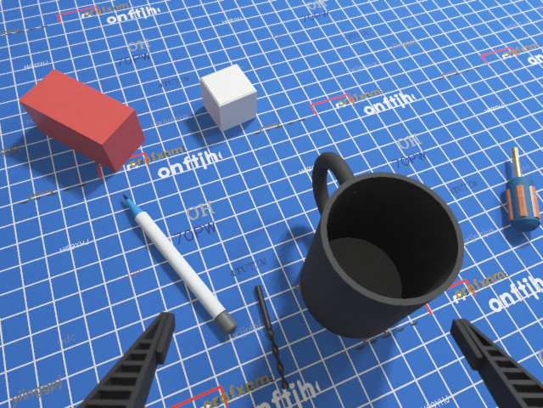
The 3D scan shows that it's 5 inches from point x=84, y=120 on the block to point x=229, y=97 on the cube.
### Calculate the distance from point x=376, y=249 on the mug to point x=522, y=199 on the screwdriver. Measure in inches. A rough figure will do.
5 inches.

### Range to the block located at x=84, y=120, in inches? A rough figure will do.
14 inches.

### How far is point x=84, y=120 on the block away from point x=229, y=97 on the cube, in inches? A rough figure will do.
5 inches.

